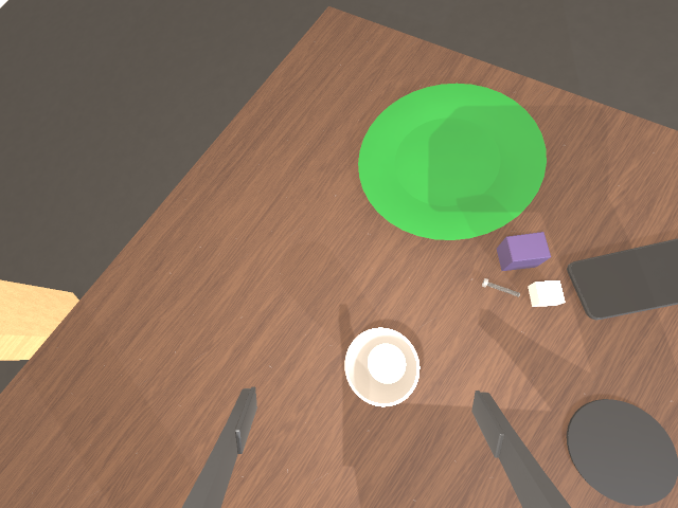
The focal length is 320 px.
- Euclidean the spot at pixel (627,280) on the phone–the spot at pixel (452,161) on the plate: 264 mm
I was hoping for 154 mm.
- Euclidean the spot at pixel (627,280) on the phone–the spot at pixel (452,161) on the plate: 264 mm
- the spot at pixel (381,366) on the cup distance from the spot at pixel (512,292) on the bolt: 192 mm
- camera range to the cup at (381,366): 417 mm
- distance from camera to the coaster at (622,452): 342 mm
